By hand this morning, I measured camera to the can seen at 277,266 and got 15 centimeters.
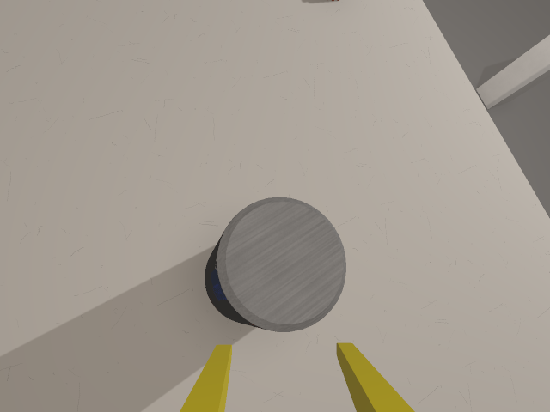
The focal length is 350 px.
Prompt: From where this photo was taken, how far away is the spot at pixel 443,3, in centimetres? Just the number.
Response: 149.4

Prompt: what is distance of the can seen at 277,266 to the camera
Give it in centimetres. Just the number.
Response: 15

